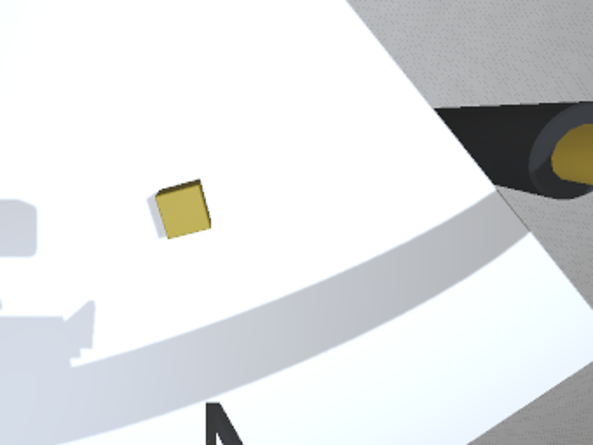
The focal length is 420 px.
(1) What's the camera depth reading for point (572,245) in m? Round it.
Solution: 1.6 m.
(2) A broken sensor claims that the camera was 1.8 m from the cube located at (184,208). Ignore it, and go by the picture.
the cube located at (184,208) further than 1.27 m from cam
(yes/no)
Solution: No.
